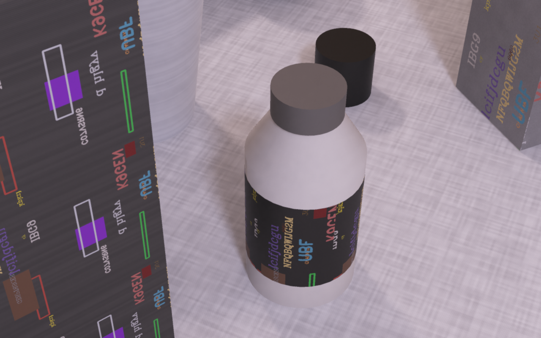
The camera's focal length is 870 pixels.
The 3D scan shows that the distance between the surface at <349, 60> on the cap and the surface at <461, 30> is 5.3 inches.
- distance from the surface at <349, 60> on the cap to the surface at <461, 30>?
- 5.3 inches
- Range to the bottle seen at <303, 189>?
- about 15.7 inches
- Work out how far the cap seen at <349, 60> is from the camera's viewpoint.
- about 21.9 inches
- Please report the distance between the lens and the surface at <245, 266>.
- about 18.8 inches
